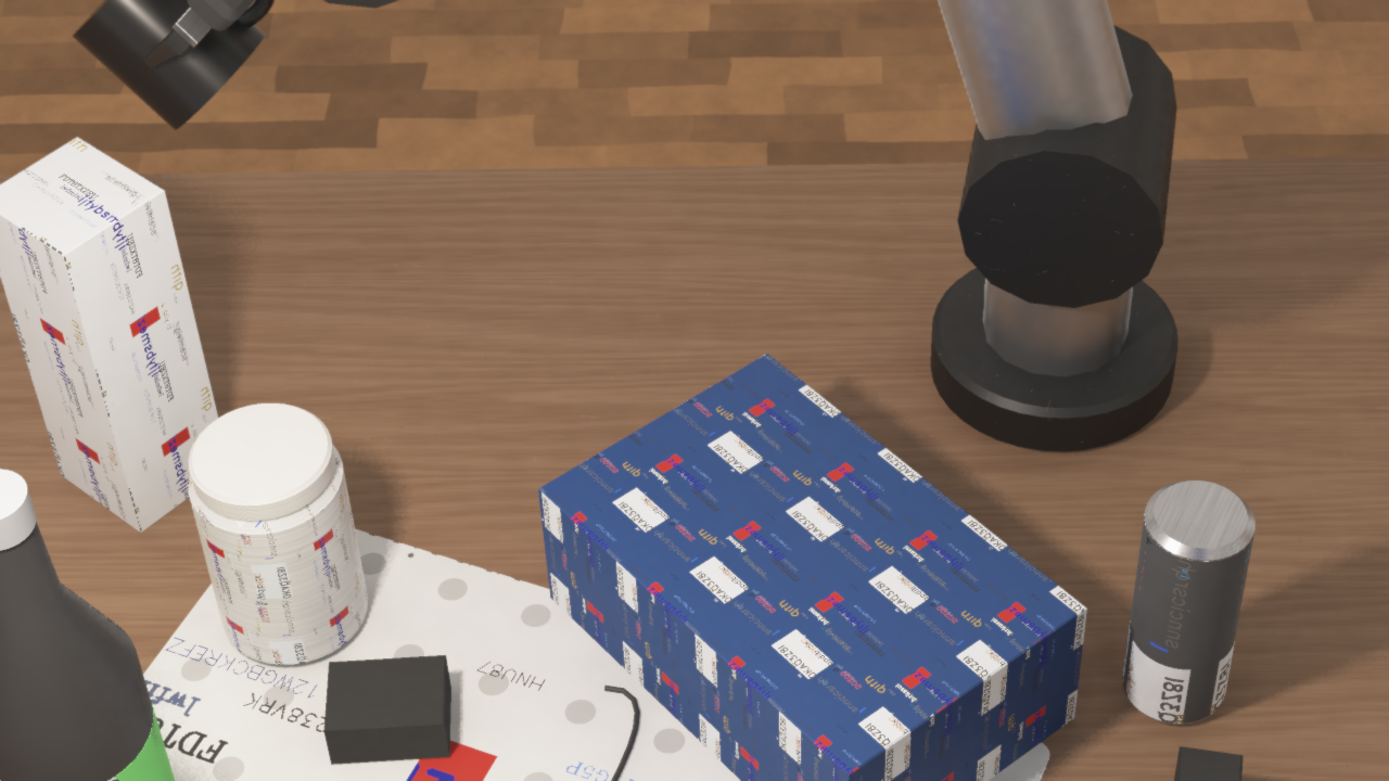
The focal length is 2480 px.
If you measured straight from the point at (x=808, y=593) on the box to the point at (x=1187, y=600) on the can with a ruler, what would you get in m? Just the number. 0.19
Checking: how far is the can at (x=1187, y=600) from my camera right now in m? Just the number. 1.21
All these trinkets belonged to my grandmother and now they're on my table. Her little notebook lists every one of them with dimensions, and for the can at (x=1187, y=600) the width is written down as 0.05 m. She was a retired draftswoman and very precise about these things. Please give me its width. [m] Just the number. 0.05
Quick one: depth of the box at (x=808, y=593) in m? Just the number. 1.2
